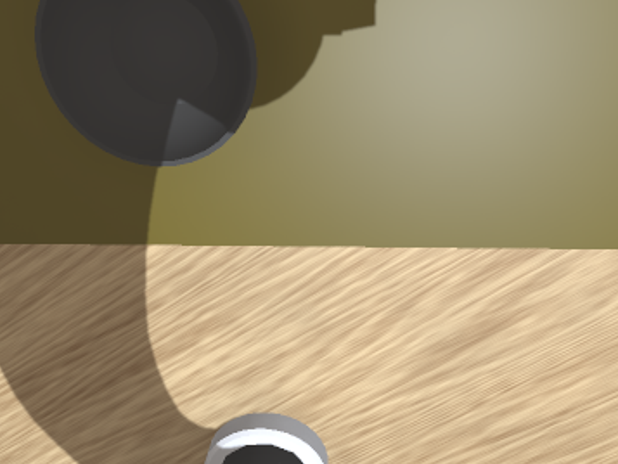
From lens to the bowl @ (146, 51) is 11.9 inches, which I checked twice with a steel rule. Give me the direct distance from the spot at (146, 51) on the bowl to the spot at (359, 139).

Straight-line distance, the spot at (146, 51) on the bowl to the spot at (359, 139): 4.2 inches.

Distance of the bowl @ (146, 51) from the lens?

The z-distance from the camera to the bowl @ (146, 51) is 11.9 inches.

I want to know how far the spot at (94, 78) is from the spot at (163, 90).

The straight-line distance between the spot at (94, 78) and the spot at (163, 90) is 1.2 inches.

